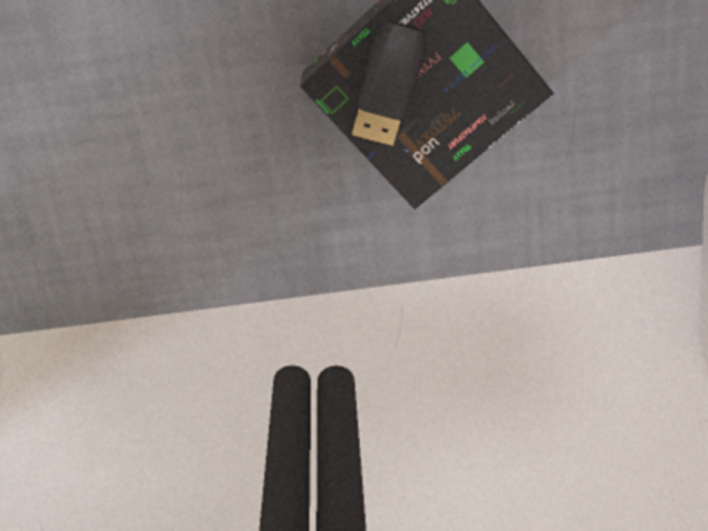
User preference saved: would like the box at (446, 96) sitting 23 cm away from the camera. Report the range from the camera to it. 27 cm
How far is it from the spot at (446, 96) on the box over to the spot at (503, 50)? 2.3 cm
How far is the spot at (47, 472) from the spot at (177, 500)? 6 cm
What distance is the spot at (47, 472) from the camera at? 36.3 cm
